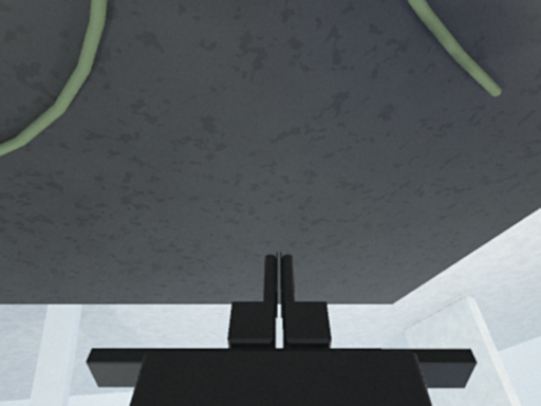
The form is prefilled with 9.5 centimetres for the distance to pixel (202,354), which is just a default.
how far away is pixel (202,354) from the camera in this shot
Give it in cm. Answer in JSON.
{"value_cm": 12}
